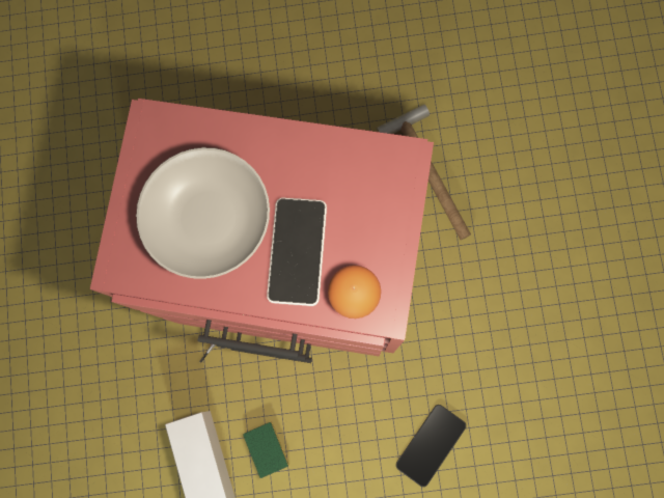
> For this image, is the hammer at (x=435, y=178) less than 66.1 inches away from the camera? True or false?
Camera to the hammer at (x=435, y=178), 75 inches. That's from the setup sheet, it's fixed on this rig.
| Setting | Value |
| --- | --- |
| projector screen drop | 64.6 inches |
False
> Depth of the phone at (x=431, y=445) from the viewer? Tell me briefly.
71.2 inches from the camera.
